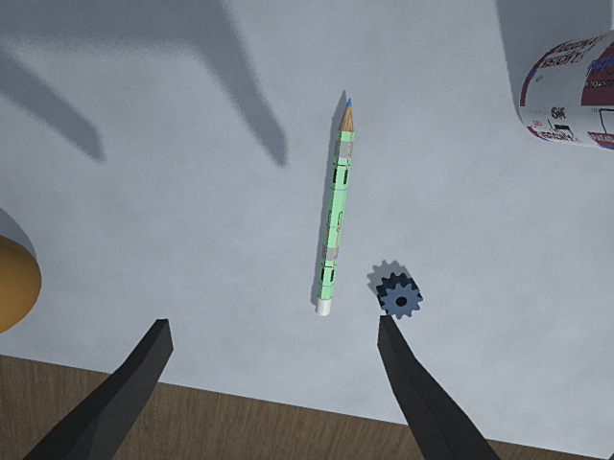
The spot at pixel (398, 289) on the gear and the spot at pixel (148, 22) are 215 mm apart.
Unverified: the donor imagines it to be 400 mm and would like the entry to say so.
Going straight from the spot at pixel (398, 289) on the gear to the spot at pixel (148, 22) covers 215 mm.
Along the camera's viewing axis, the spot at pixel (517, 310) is 241 mm out.
